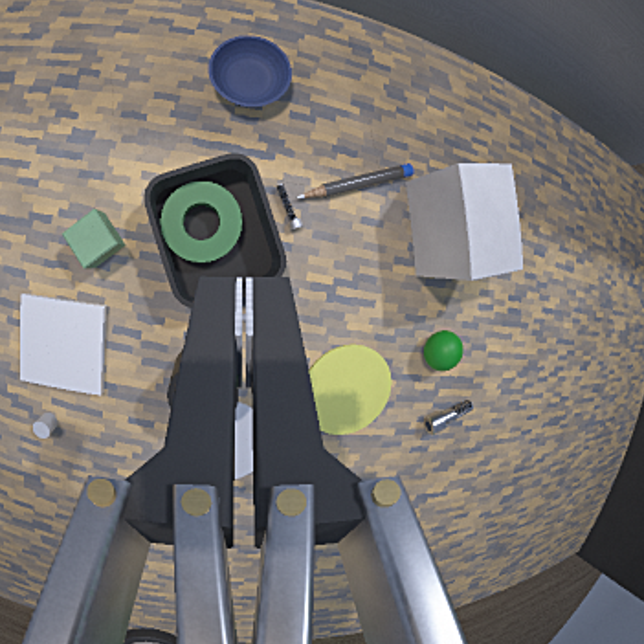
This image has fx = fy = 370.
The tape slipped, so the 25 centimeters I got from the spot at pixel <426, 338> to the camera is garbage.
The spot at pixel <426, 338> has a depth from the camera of 40.1 centimeters.
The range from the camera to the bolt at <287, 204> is 32.1 centimeters.
